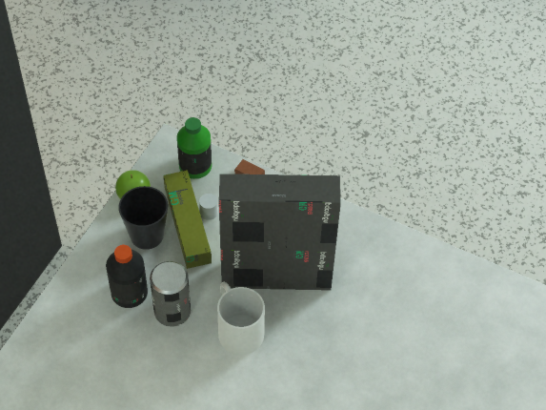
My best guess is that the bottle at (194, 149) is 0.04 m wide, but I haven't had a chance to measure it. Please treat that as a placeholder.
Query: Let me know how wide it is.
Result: 0.06 m
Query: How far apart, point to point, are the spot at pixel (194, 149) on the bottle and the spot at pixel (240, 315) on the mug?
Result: 0.33 m
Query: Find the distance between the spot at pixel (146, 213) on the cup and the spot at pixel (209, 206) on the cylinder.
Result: 0.12 m
